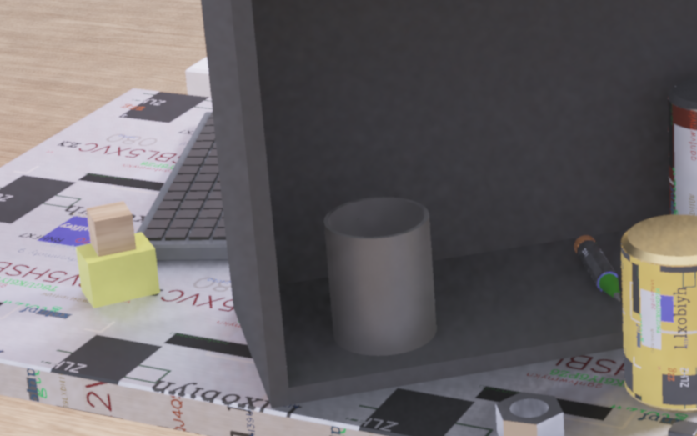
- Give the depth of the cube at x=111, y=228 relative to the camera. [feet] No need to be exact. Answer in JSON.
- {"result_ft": 5}
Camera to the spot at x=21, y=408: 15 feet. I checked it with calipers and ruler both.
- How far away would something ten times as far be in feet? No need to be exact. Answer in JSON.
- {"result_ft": 150}
